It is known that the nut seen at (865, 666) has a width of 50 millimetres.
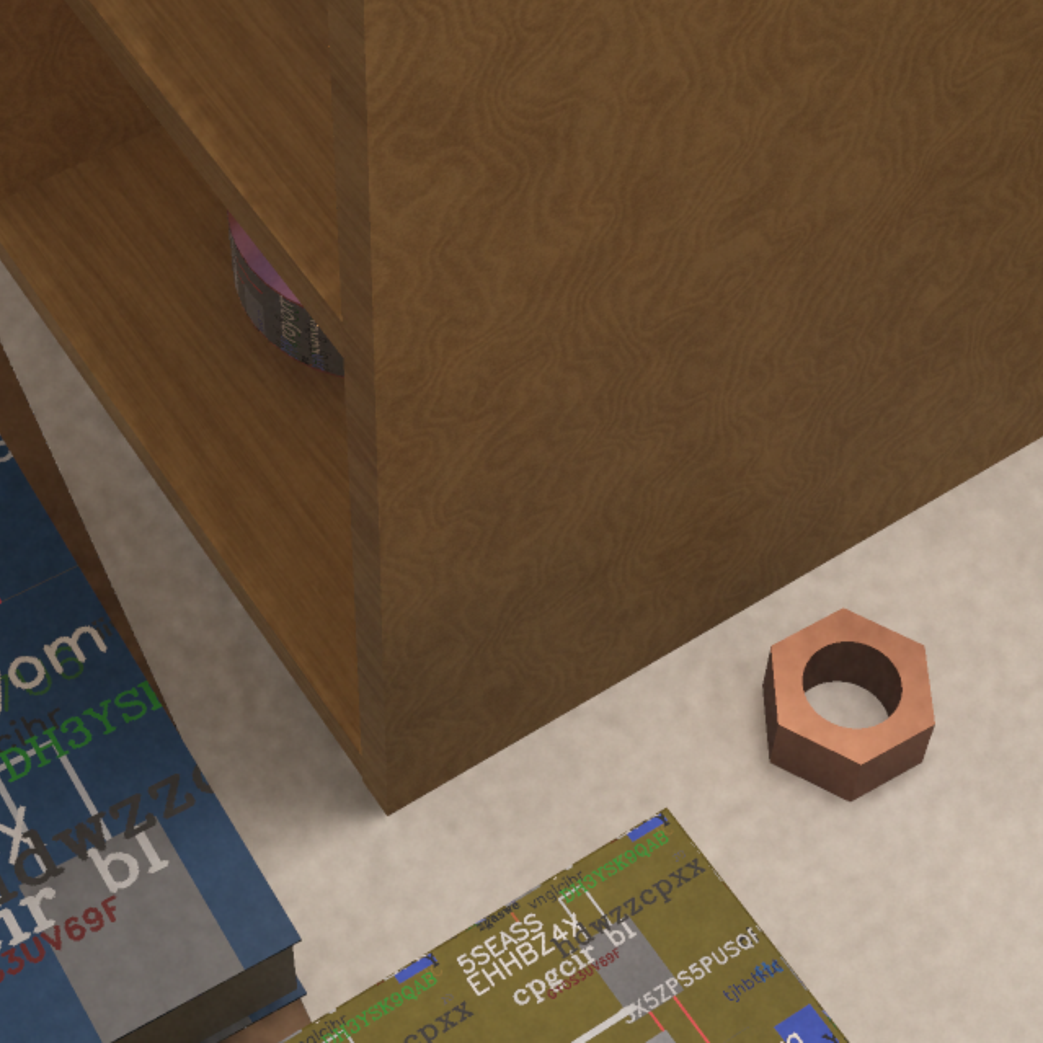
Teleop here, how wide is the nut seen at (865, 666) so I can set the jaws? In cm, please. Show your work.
Physical span ≈ 5.0 cm (your figure)
No estimate is needed, so the answer is 5.0 cm.
